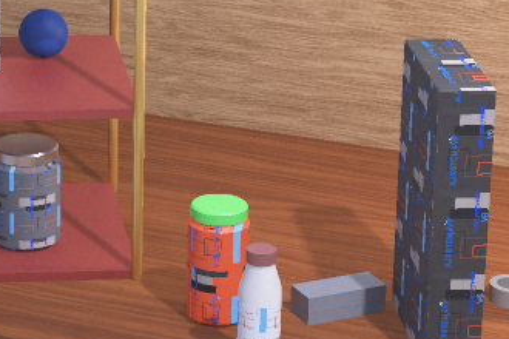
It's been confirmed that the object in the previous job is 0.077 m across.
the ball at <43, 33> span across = 0.06 m.
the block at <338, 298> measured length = 0.1 m.
